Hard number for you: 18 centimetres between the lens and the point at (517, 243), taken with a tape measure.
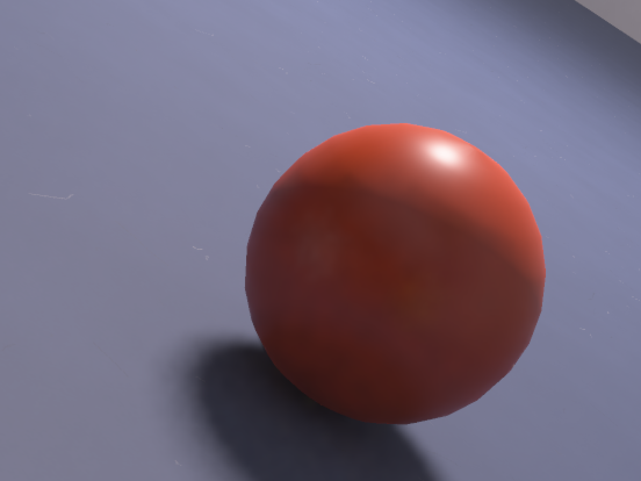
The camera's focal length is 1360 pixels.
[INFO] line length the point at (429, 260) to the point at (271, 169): 13 centimetres.
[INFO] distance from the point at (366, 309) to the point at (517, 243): 2 centimetres.
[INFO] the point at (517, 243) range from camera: 18 centimetres.
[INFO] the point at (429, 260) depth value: 17 centimetres.
